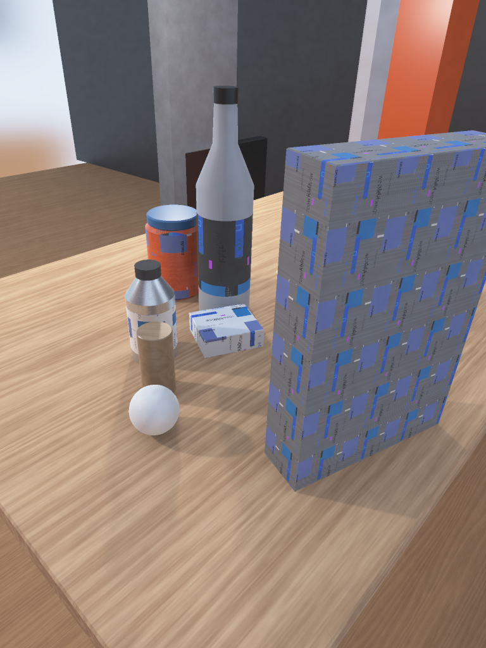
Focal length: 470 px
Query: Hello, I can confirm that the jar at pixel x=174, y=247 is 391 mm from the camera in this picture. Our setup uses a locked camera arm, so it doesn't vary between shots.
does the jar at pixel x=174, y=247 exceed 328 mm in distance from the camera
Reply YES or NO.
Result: YES
